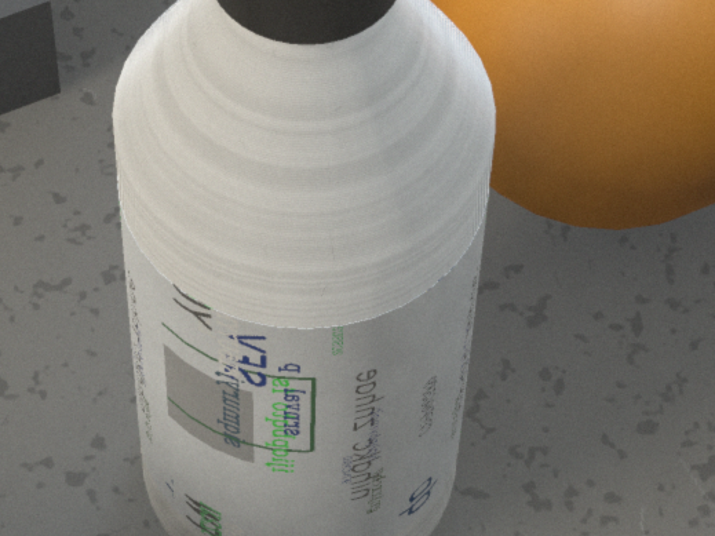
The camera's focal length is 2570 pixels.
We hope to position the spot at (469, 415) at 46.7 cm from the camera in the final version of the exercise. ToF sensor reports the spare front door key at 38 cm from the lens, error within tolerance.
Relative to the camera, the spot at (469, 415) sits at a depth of 52.1 cm.
